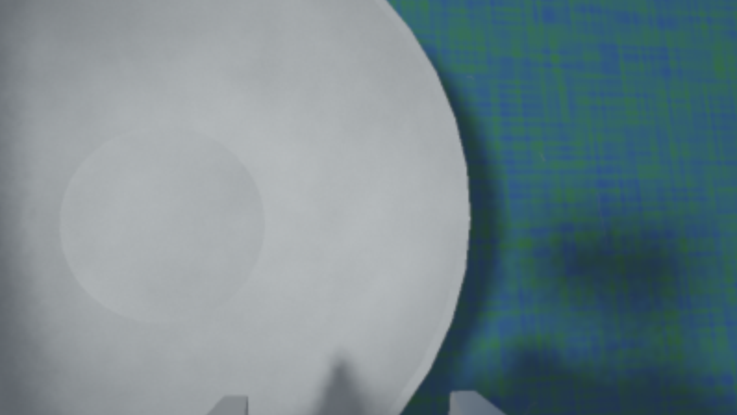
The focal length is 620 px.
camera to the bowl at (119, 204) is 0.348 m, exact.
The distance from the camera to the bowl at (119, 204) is 0.348 m.
